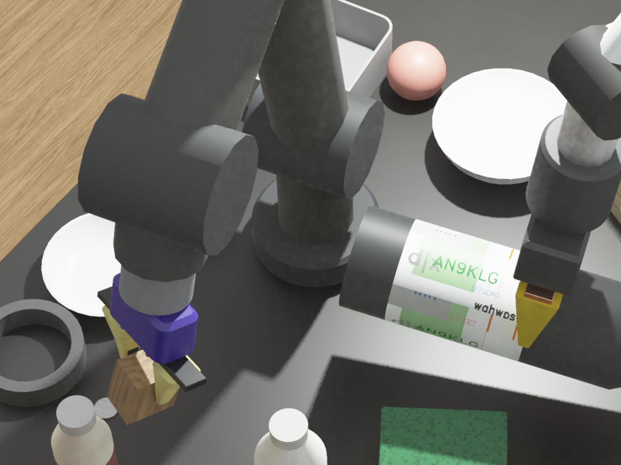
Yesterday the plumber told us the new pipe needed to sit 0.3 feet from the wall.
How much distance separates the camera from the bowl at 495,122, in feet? 6.4
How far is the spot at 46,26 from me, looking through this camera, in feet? 10.6
